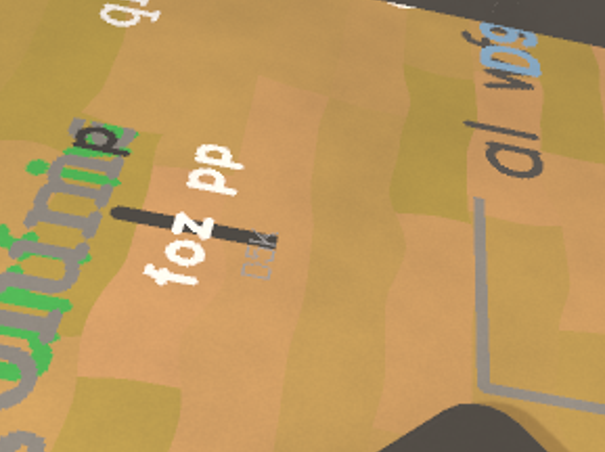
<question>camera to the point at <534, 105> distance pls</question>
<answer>10.8 in</answer>
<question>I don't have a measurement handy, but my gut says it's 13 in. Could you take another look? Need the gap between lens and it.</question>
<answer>10.8 in</answer>
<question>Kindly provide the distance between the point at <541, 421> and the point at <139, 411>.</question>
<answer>3.2 in</answer>
